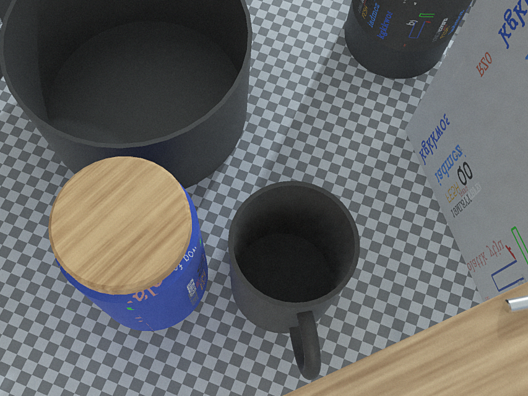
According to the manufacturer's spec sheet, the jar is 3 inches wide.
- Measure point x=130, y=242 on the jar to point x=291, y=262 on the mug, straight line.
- approx. 6 inches
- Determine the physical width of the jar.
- 3 inches
